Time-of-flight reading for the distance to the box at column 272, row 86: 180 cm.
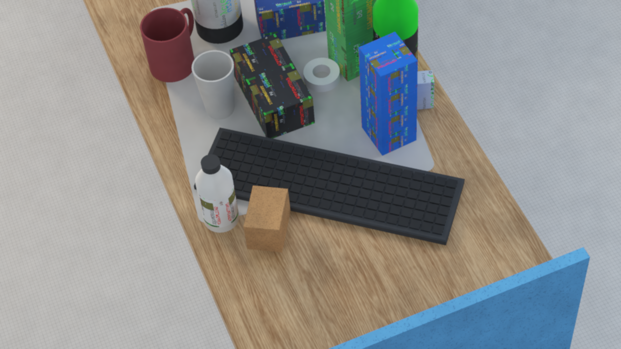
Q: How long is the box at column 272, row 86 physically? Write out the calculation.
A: Distance = 180.0 cm, as given
Endpoints: (250, 42), (295, 130)
Span in the image = √((295 − 250)² + (130 − 42)²) = 99 px
Focal length ≈ 1270 px
True span = distance × span in the image ÷ focal length = 180.0 × 99 ÷ 1270 = 14.0 cm
